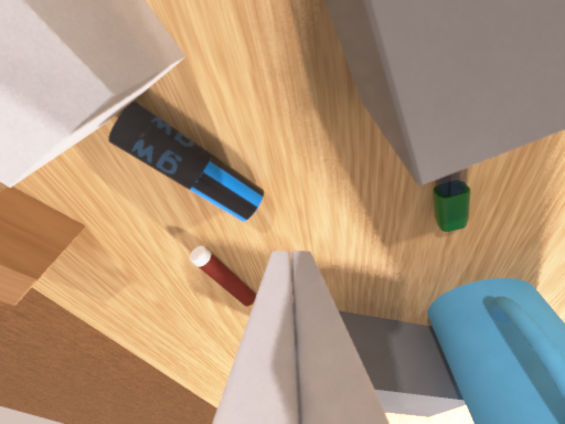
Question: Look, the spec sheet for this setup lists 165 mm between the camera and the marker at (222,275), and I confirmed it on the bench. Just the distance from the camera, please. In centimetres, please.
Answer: 16.5 centimetres.

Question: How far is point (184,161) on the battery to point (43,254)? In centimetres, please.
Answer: 9.9 centimetres.

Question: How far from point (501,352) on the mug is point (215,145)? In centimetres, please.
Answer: 19.9 centimetres.

